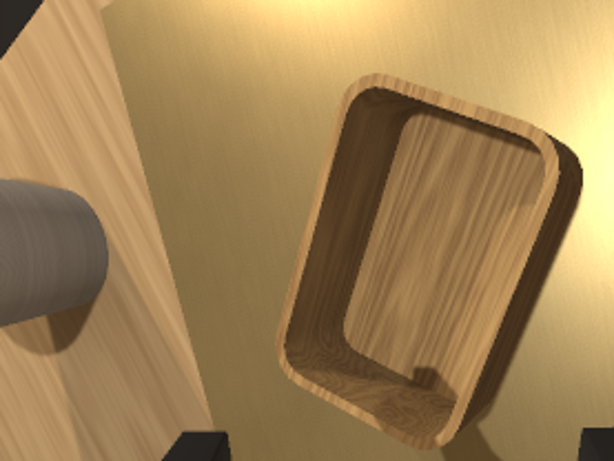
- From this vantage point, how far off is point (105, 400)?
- 343 millimetres
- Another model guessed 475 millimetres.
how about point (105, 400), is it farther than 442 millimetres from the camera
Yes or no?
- No
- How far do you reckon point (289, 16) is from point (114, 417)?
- 229 millimetres
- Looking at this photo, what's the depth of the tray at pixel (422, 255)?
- 226 millimetres
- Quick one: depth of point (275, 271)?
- 271 millimetres
